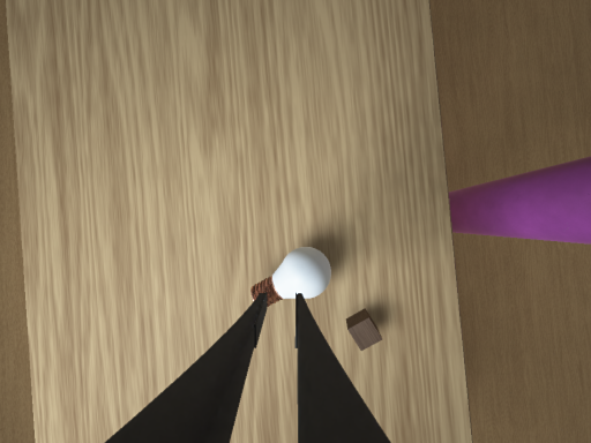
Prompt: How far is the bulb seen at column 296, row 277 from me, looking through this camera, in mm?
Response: The camera sees the bulb seen at column 296, row 277 at a depth of 191 mm.

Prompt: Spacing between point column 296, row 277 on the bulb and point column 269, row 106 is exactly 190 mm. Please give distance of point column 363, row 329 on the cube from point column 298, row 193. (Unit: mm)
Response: As the crow flies, point column 363, row 329 on the cube to point column 298, row 193 is 152 mm.

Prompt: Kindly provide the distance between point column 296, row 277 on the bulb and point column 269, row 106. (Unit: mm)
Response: The segment joining point column 296, row 277 on the bulb and point column 269, row 106 has a length of 190 mm.

